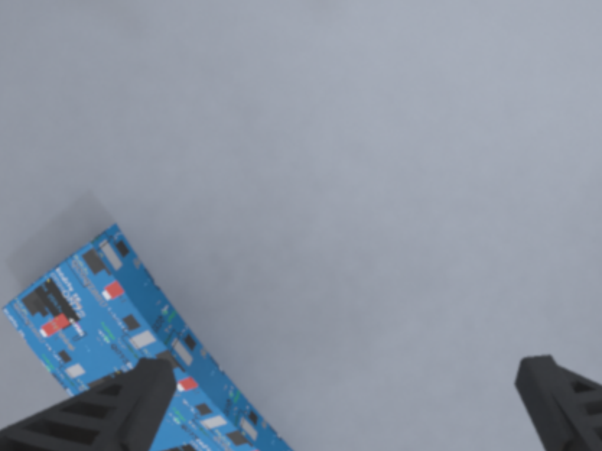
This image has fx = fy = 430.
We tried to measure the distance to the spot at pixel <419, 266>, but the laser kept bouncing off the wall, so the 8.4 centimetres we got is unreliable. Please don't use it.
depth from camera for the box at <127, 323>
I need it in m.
0.216 m
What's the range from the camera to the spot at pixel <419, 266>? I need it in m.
0.218 m
